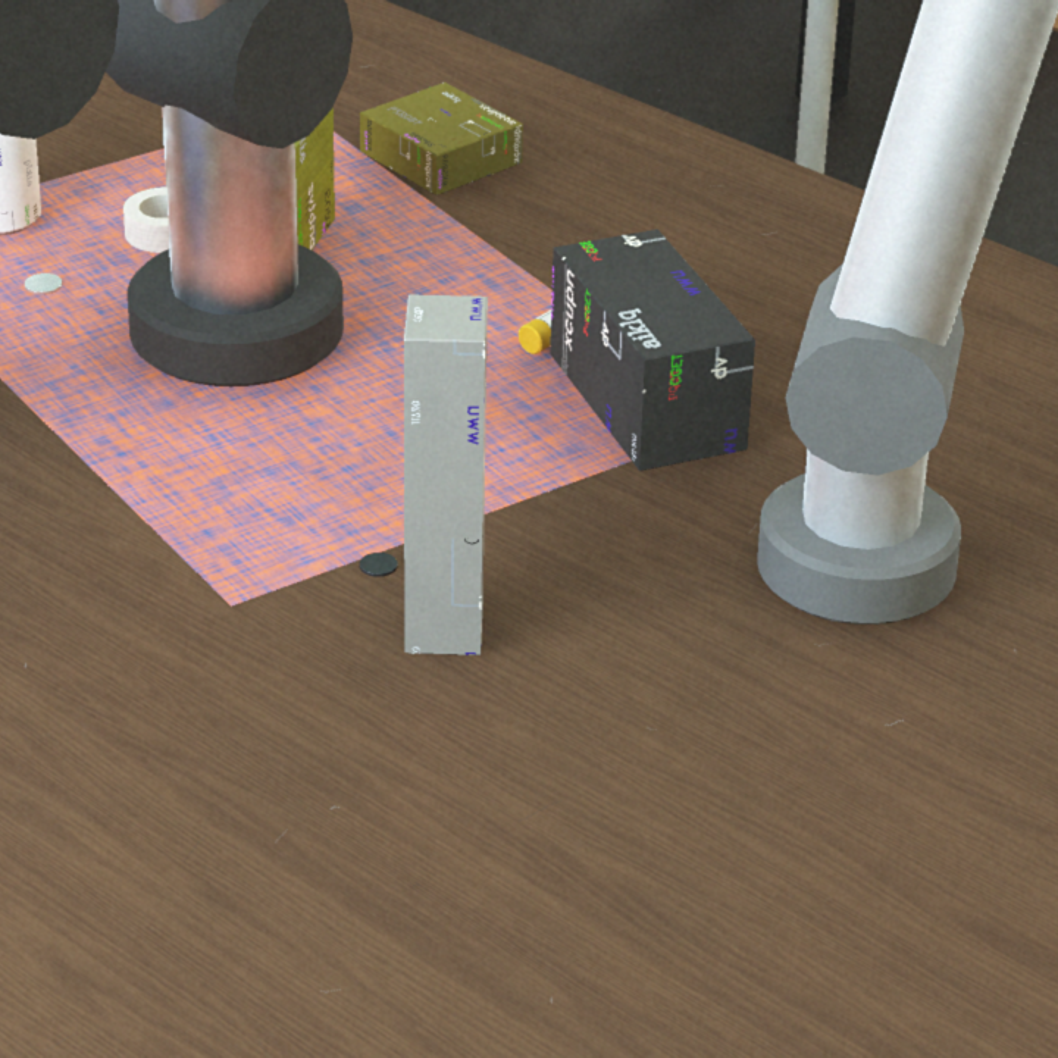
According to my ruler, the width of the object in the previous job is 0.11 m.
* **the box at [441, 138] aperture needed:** 0.09 m
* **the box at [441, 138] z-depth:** 1.94 m
